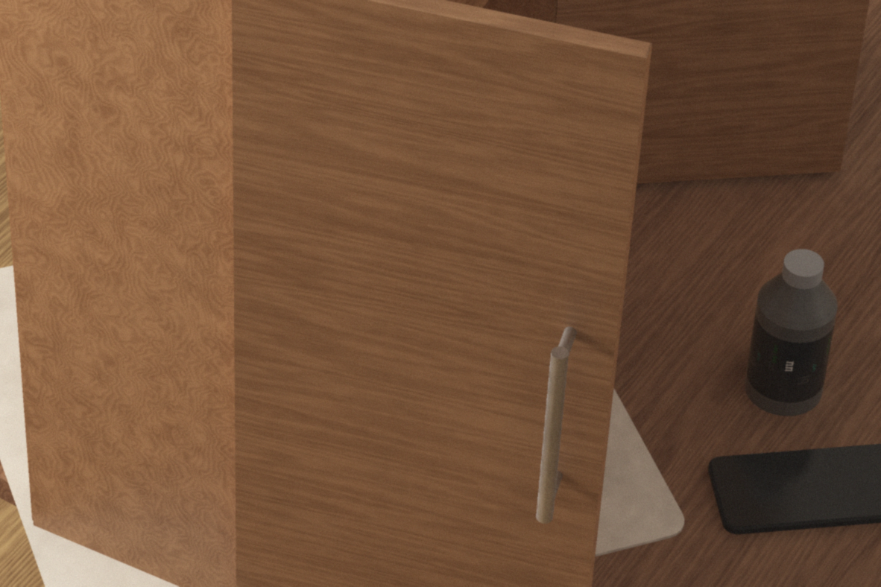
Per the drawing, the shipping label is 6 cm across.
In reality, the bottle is 6 cm wide.
